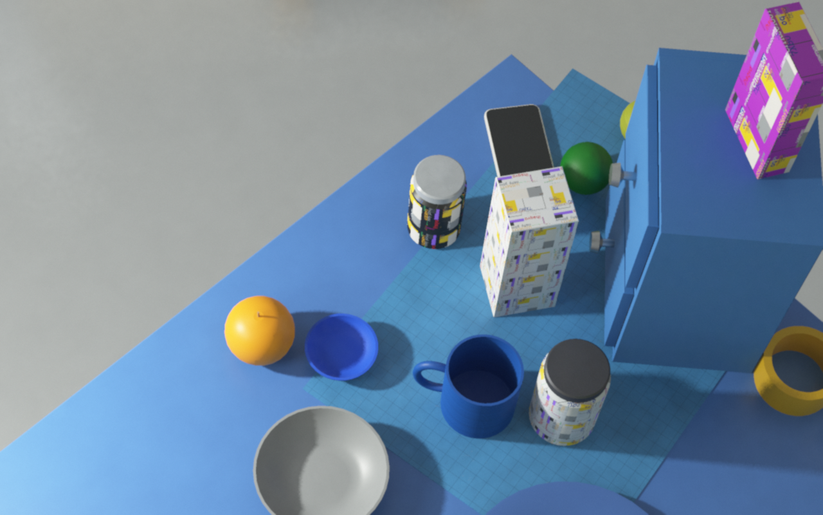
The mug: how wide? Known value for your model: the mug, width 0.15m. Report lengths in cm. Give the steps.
True span = 15.0 cm (your figure)
Answer: 15.0 cm
